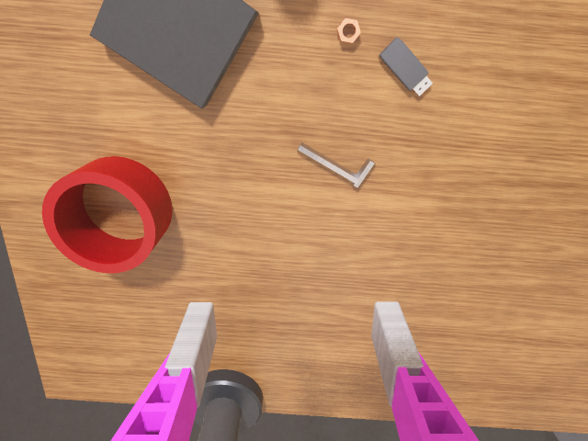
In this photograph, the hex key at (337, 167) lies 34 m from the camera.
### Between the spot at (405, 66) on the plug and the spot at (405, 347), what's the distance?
Approximately 25 cm.

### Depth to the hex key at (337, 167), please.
About 34 cm, going by the photo. Is 34 m a typo?

